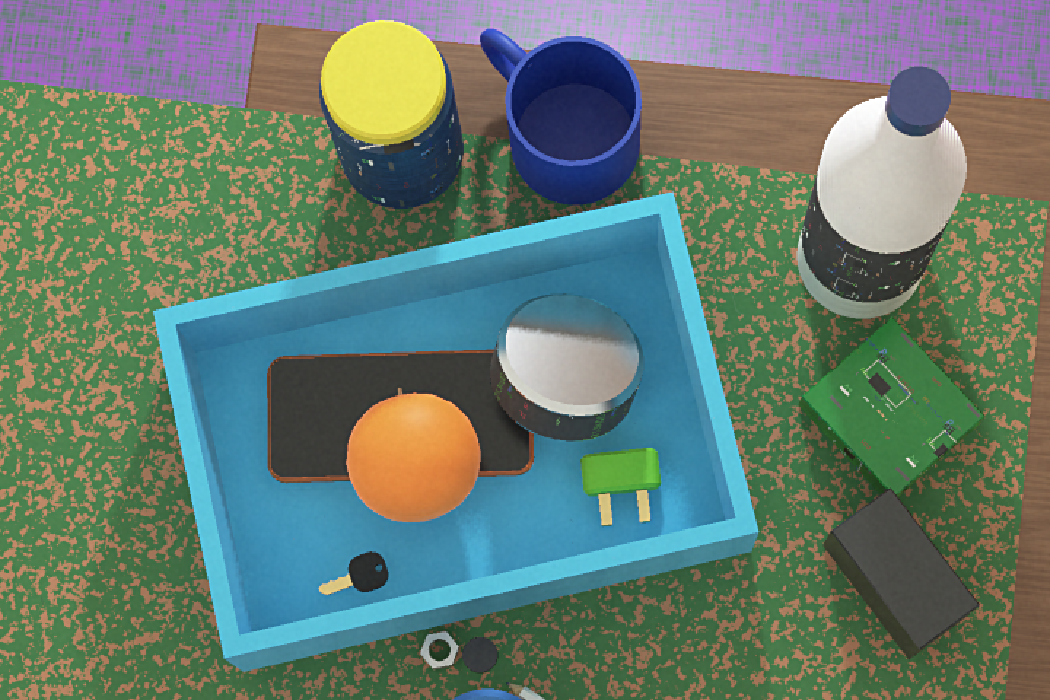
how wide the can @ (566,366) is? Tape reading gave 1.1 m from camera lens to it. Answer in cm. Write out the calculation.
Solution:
Distance = 110.0 cm (your figure)
Edges: (496, 347), (637, 387)
Span in the image = sqrt((637 - 496)^2 + (387 - 347)^2) = 147 px
Focal length: about 2580 px
Real span = distance * span in the image / focal length = 110.0 * 147 / 2580 = 6.3 cm
